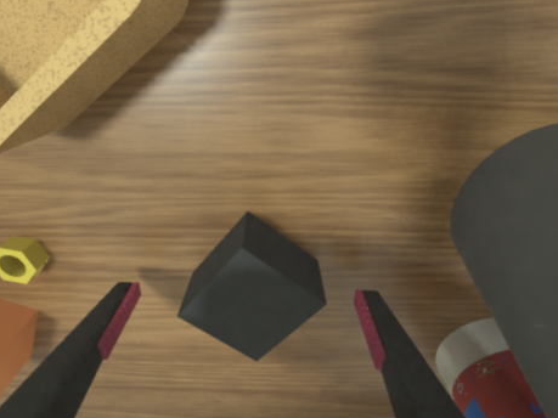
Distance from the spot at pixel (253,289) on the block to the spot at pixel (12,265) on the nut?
Roughly 4 inches.
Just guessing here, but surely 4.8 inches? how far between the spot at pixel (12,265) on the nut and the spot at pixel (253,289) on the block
Roughly 4 inches.
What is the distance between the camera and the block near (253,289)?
Roughly 4.1 inches.
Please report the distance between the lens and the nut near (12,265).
Roughly 4.8 inches.
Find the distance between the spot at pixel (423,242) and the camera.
Roughly 4.9 inches.
